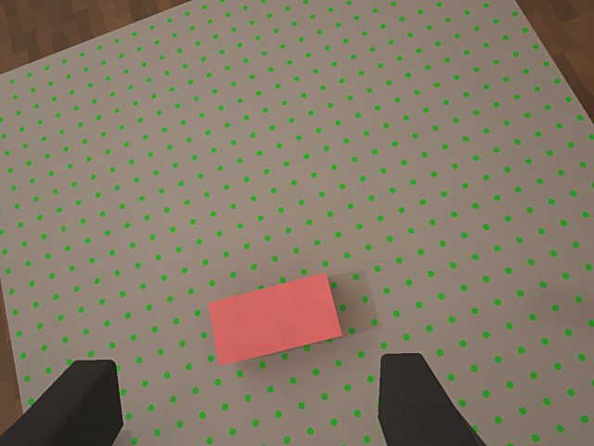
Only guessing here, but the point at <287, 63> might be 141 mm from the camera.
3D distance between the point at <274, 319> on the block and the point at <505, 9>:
352 mm.
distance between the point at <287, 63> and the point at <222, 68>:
64 mm.
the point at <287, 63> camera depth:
358 mm.
